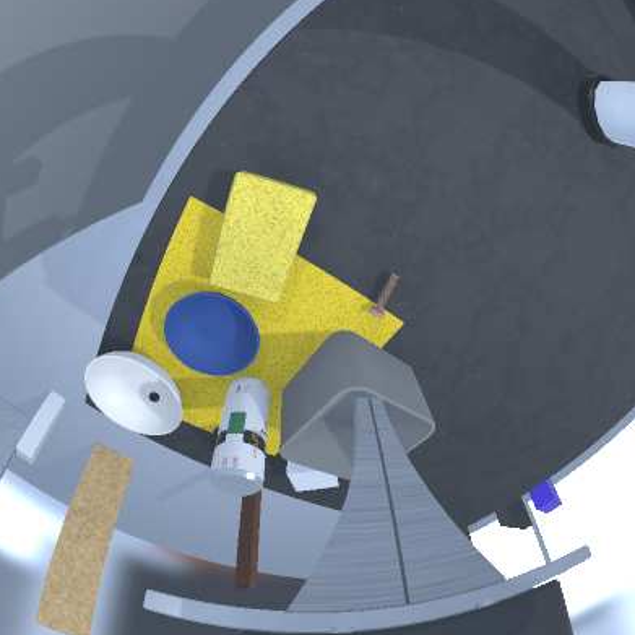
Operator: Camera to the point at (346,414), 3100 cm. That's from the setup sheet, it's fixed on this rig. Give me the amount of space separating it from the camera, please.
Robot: About 39.4 cm, going by the photo. Is 3100 cm a typo?
